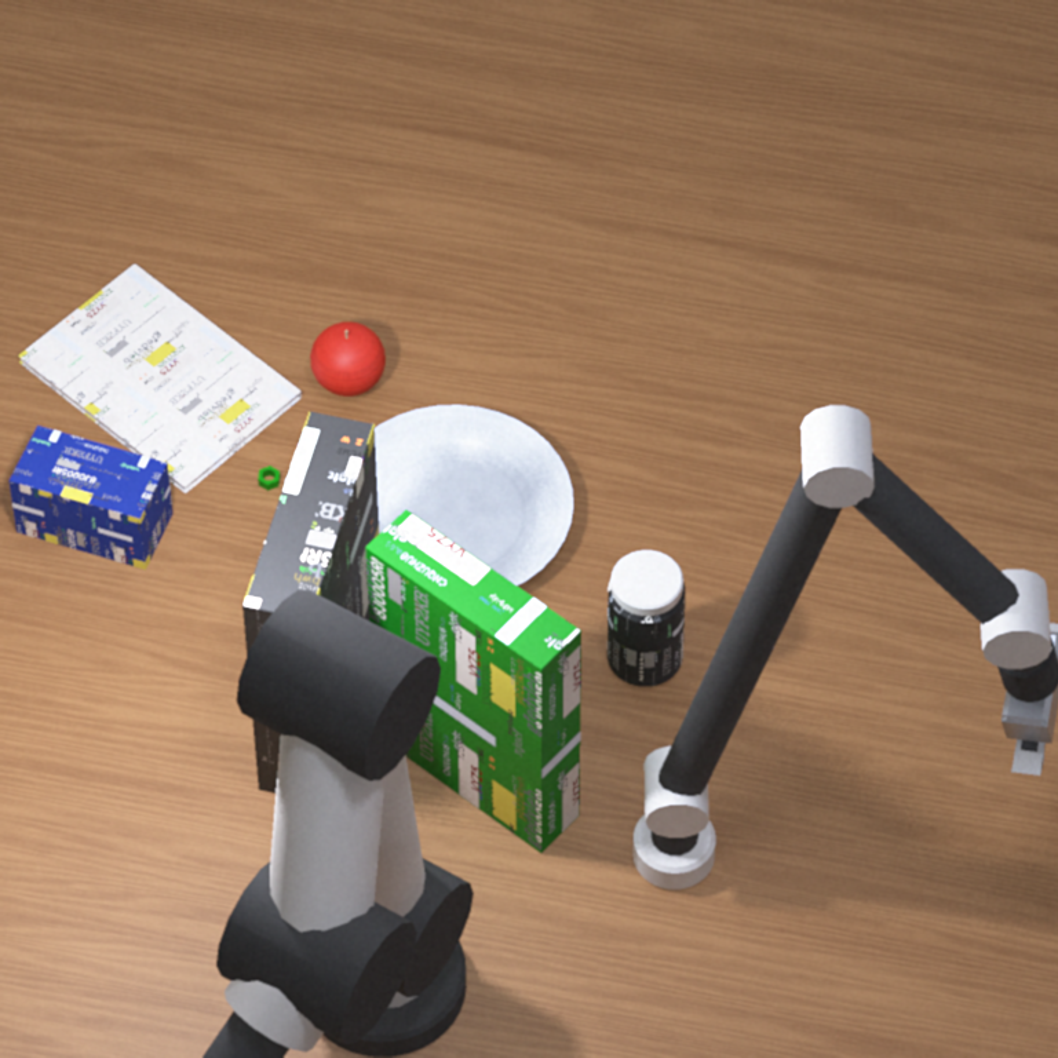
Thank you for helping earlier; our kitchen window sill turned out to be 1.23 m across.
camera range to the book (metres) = 4.59
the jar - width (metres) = 0.07
